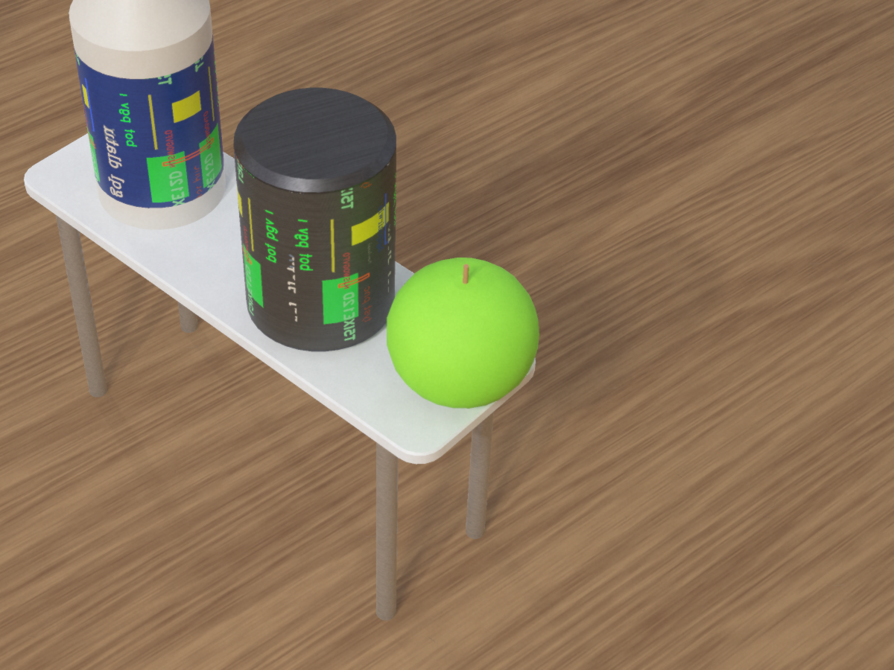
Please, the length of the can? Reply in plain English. That's around 126 mm.
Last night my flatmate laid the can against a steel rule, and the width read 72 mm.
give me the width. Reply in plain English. That's given as 72 mm.
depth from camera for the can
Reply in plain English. That's 723 mm.
